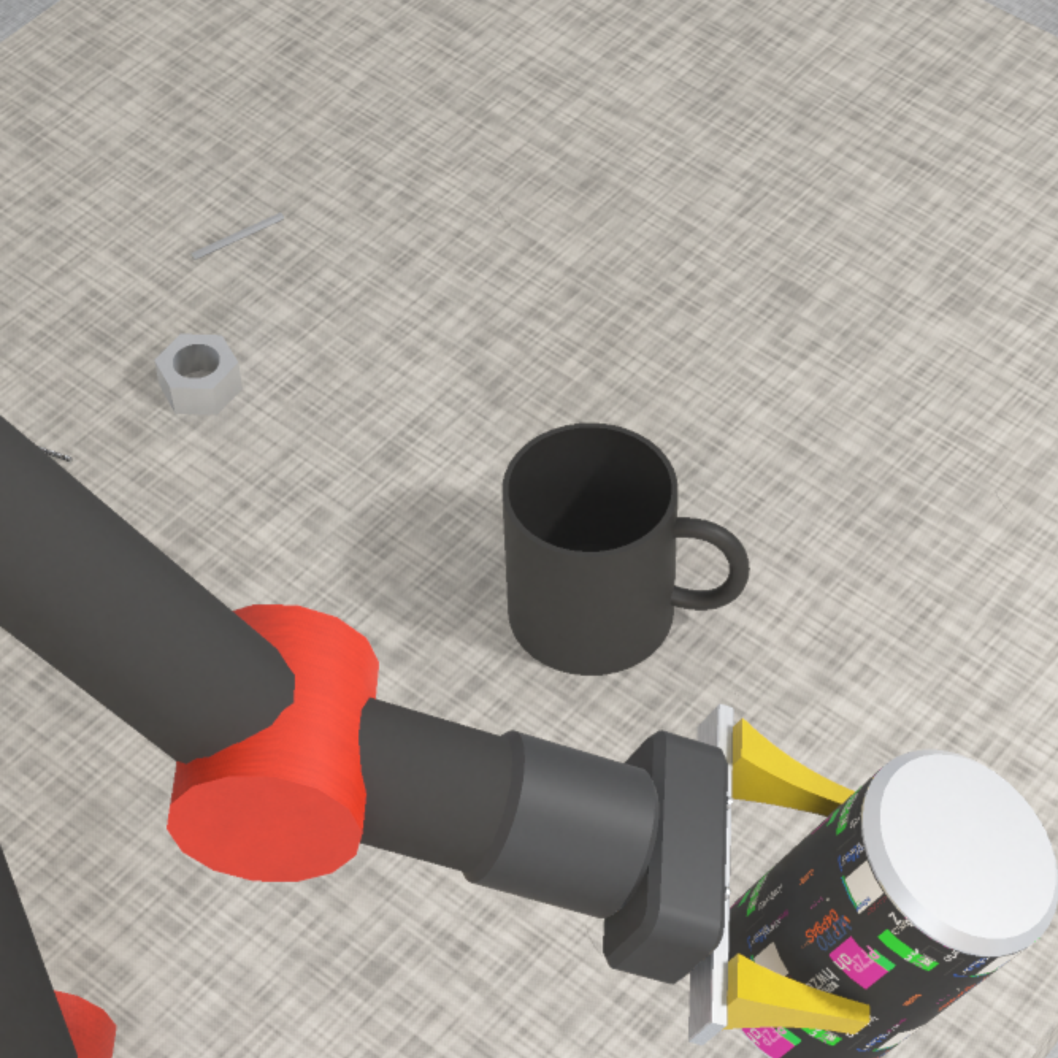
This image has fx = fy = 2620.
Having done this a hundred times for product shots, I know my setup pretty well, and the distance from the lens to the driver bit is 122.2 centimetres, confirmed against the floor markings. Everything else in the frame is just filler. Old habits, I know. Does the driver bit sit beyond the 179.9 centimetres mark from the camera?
no

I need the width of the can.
approx. 8.1 centimetres

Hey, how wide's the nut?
approx. 3.5 centimetres

